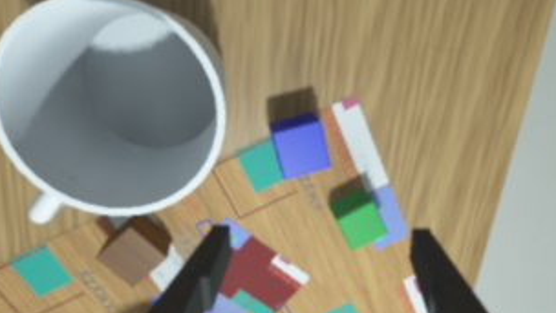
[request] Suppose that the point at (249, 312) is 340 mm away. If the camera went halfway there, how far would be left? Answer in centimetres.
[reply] 17
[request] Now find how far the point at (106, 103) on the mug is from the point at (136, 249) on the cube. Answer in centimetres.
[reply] 9.5
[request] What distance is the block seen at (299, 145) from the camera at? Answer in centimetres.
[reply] 27.5
